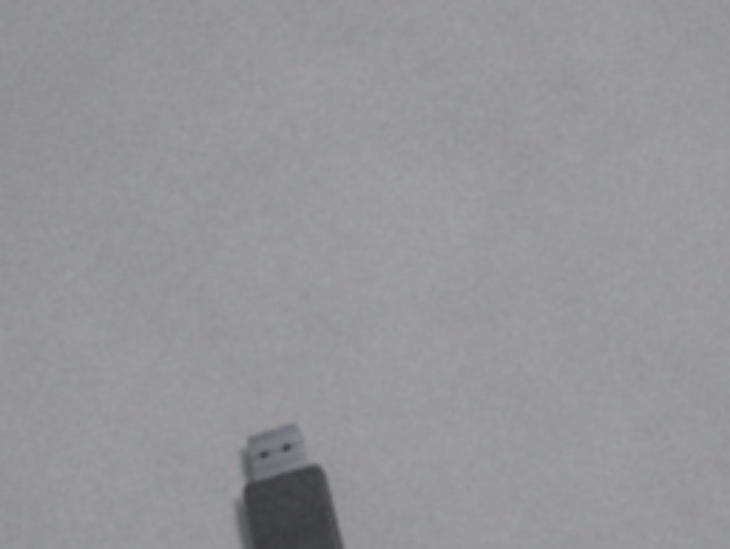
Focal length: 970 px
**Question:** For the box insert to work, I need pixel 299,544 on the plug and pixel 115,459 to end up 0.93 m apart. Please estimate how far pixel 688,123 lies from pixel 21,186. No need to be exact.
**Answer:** roughly 0.19 m

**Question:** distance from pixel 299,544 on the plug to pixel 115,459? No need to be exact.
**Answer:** roughly 0.06 m

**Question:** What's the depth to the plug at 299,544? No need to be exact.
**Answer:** roughly 0.2 m

